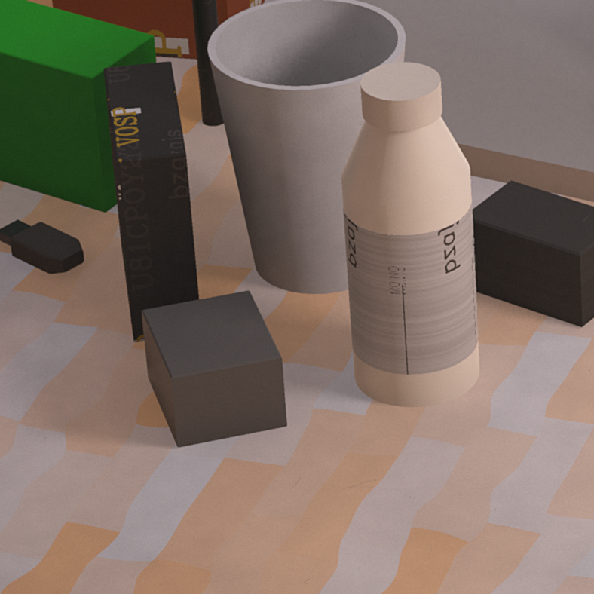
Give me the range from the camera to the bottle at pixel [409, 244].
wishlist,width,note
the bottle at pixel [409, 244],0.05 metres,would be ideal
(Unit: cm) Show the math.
Real size ~ 4.8 cm
Edge pixels: (345, 238), (473, 231)
Apparent size = sqrt((473 - 345)**2 + (238 - 231)**2) = 128 px
Focal length ~ 4000 px
Depth = focal length * real size / apparent size = 4000 * 4.8 / 128 = 150.0 cm
